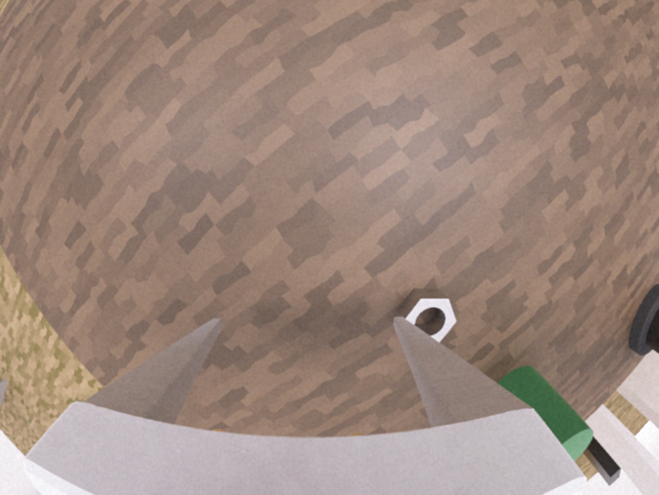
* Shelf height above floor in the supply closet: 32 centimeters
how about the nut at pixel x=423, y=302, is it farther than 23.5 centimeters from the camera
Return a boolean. False
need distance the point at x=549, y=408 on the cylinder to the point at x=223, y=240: About 26.1 centimeters
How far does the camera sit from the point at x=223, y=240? About 17.8 centimeters
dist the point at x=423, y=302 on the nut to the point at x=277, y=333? About 9.7 centimeters
